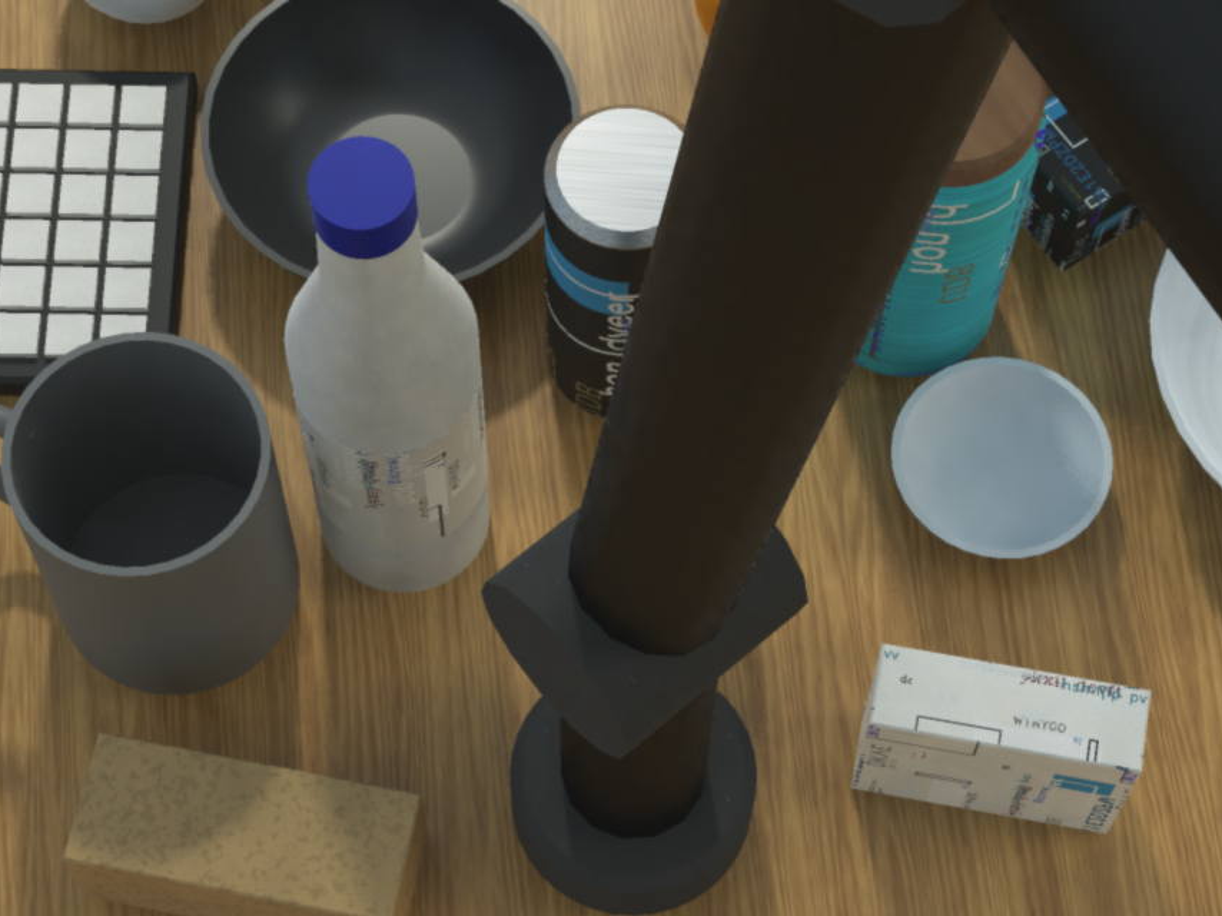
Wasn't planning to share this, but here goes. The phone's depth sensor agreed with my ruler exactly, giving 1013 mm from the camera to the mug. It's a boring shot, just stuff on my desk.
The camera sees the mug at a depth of 1013 mm.
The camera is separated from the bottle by 864 mm.
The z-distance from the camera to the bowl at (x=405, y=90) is 1076 mm.
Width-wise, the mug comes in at 86 mm.
